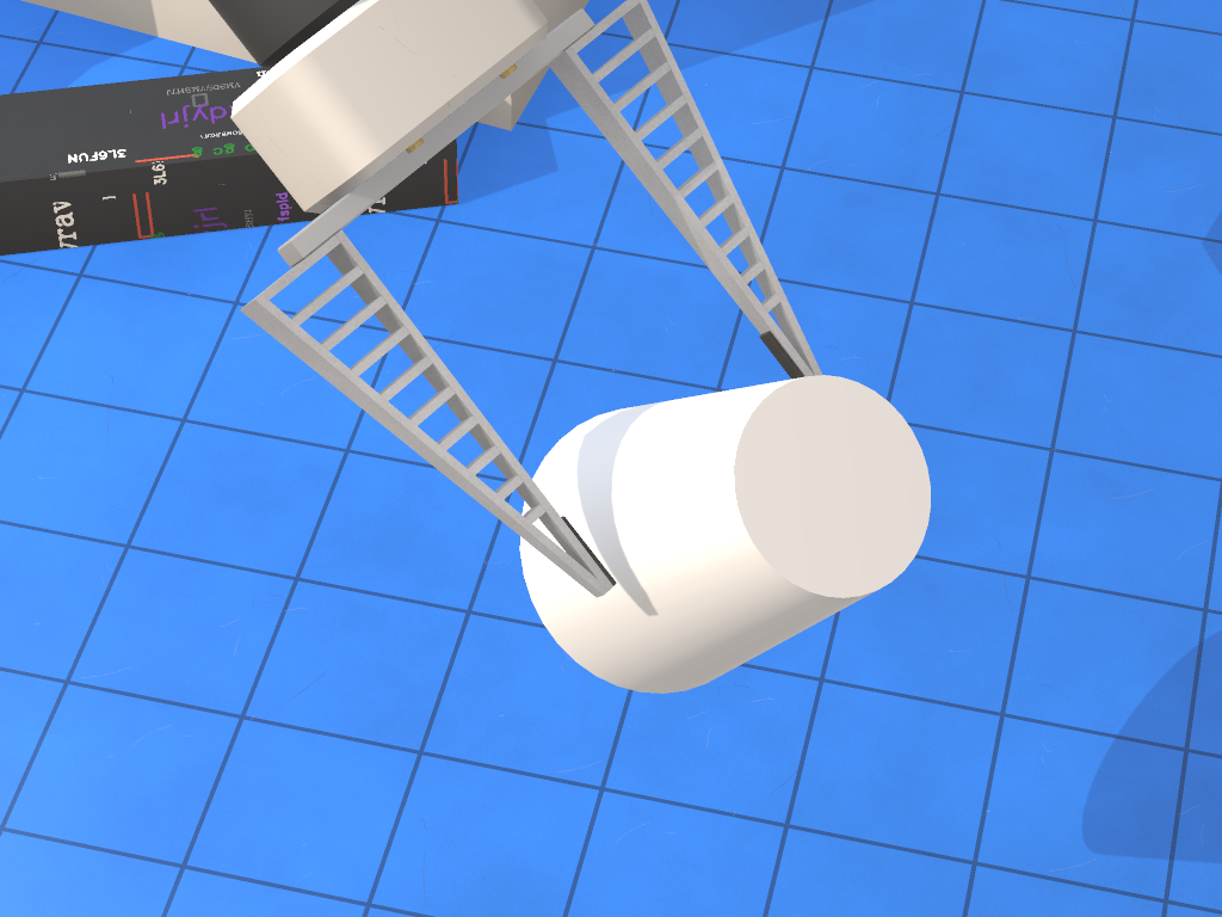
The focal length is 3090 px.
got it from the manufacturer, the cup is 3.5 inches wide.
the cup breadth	3.5 inches.
